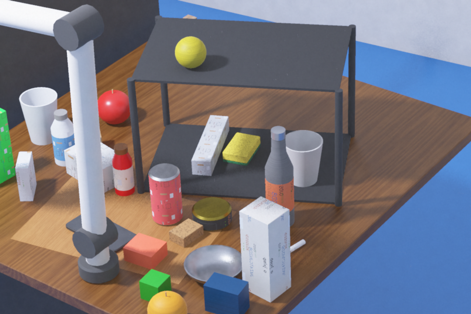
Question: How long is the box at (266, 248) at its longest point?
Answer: 0.21 m

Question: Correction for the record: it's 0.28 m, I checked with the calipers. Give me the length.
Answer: 0.28 m

